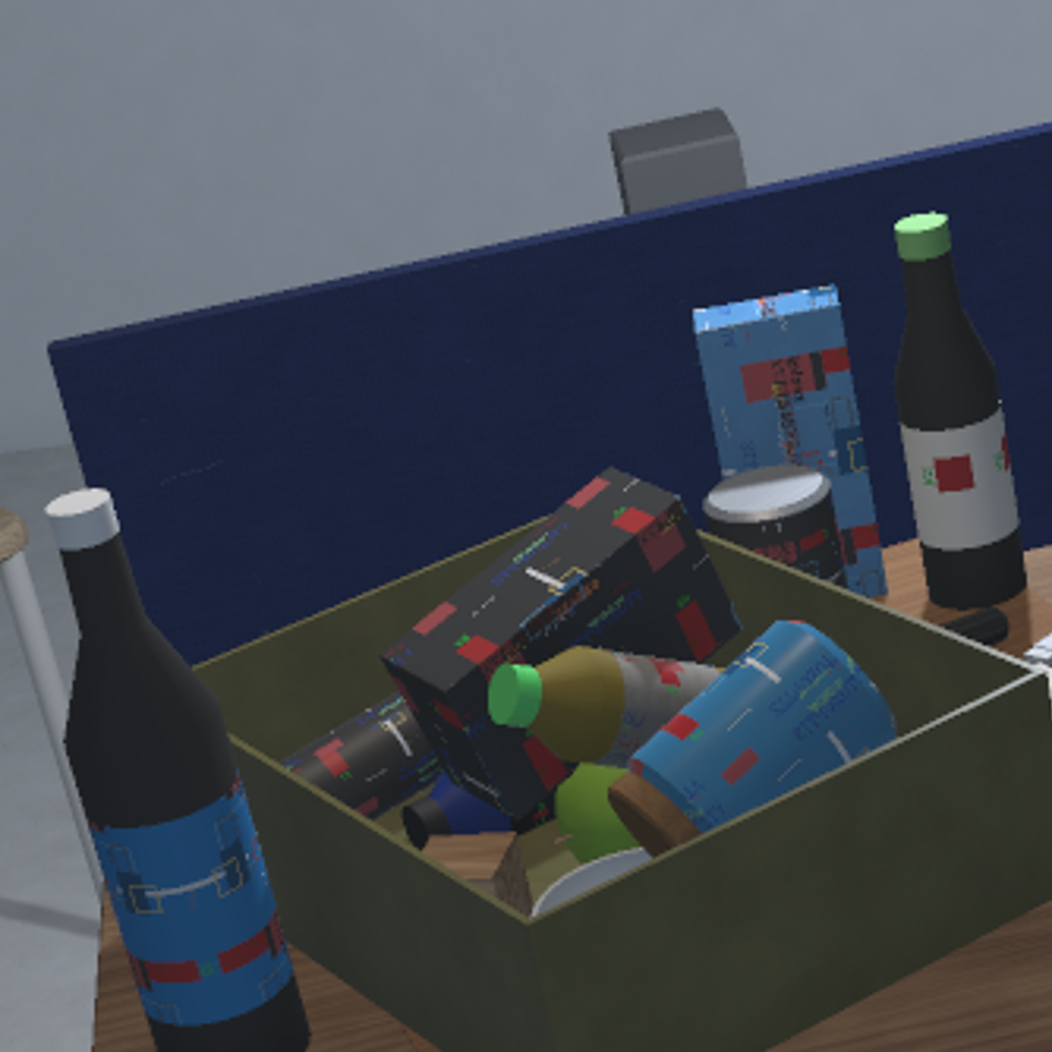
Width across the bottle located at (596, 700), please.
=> 0.06 m.
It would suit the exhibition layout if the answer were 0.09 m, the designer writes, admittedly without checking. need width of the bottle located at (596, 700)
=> 0.06 m.
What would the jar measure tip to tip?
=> 0.13 m.
